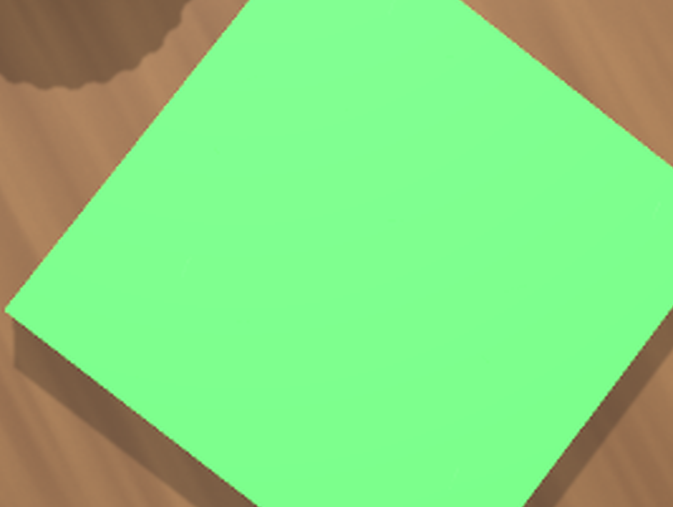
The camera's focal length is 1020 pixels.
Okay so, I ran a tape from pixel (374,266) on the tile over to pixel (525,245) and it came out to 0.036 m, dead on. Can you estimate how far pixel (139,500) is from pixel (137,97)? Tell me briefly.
It comes to 0.097 m.
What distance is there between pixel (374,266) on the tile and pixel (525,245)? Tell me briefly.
Straight line: 0.036 m.
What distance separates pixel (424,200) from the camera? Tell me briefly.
The camera is 0.242 m from pixel (424,200).
